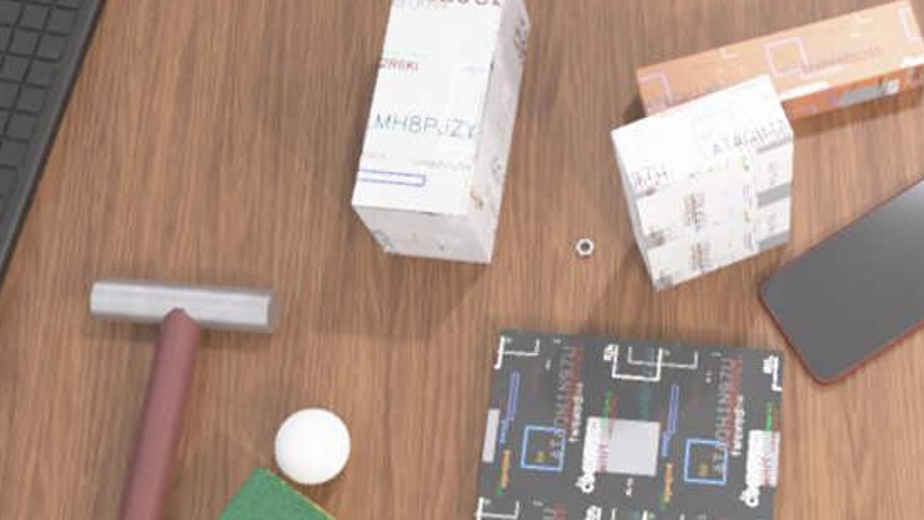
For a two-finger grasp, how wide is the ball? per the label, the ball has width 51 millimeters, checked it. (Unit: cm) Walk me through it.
True size = 5.1 cm, as given
There's nothing to calculate: the width is 5.1 cm.
